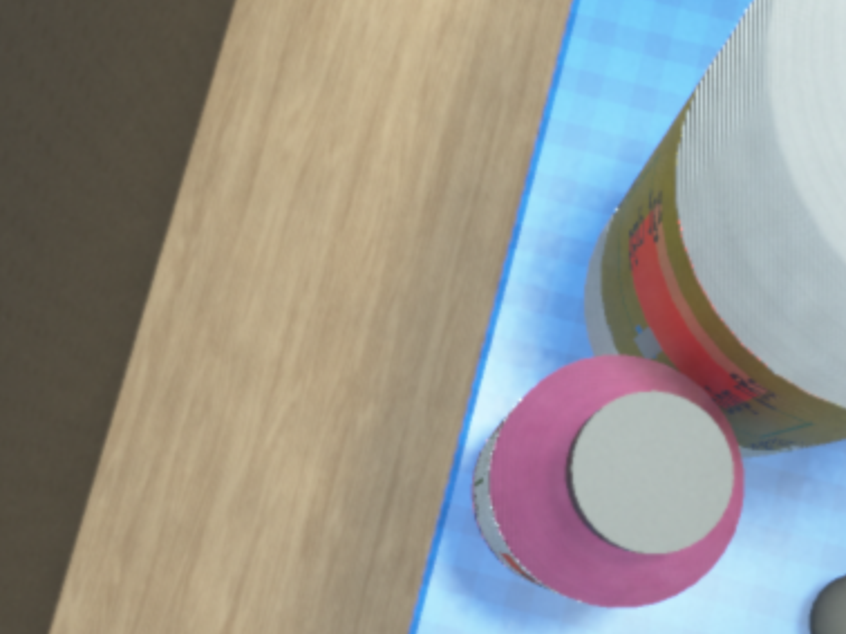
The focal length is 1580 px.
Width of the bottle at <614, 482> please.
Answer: 54 millimeters
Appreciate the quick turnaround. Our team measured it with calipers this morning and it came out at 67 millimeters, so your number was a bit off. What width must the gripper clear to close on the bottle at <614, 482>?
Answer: 67 millimeters
